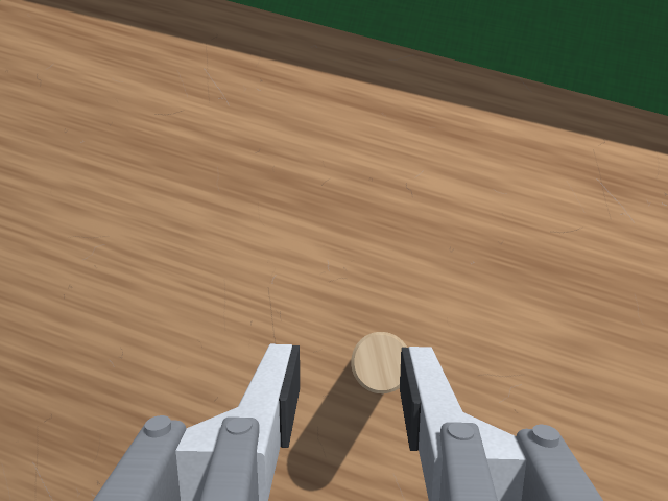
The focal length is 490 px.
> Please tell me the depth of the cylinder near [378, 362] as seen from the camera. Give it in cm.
18.8cm.
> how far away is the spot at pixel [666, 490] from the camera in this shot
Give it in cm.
23.4cm.
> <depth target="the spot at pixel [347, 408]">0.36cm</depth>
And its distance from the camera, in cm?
I think there's been a mix-up: it looks like 24.9cm, not 0.36cm.
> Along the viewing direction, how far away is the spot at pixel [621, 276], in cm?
25.7cm.
